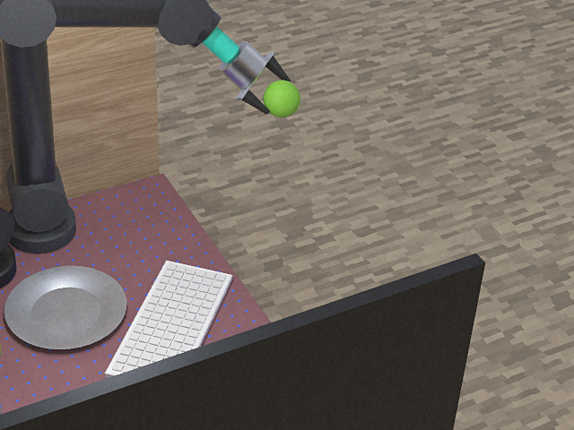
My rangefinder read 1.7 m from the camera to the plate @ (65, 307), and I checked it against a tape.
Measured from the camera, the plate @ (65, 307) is 1.7 m away.
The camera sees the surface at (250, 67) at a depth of 1.8 m.
